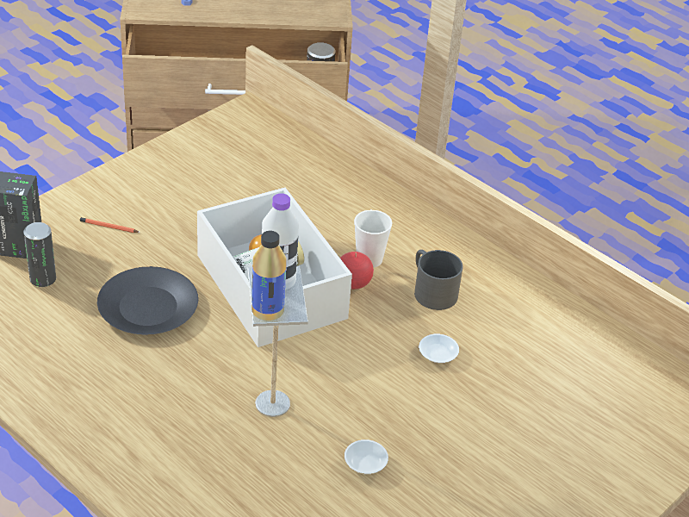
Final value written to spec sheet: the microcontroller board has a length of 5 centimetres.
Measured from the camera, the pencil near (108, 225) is 282 centimetres away.
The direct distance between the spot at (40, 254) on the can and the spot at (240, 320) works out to 42 centimetres.
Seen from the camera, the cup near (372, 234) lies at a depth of 270 centimetres.
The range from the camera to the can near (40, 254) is 261 centimetres.
